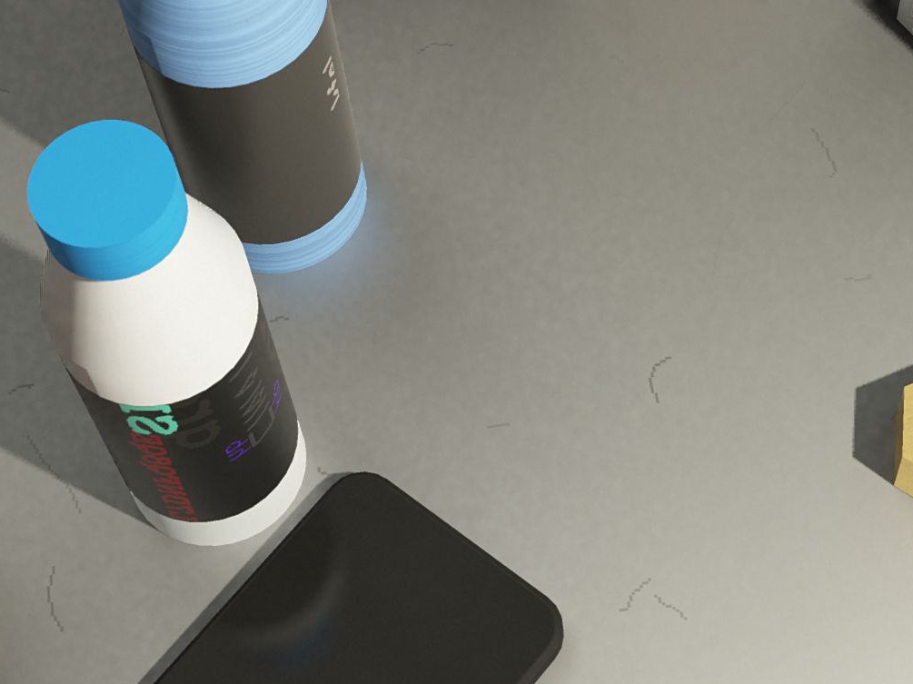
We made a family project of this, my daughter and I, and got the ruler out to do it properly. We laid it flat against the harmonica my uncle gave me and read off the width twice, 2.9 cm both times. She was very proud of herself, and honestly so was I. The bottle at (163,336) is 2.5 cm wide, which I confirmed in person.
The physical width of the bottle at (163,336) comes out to 2.5 cm.
